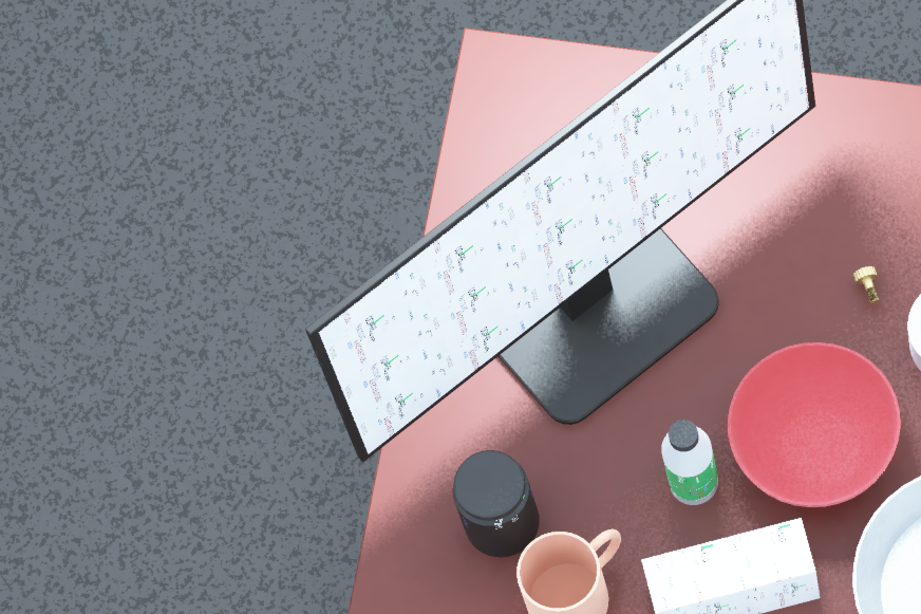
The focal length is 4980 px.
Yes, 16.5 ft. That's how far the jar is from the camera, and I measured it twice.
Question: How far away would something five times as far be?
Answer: 82.5 ft.

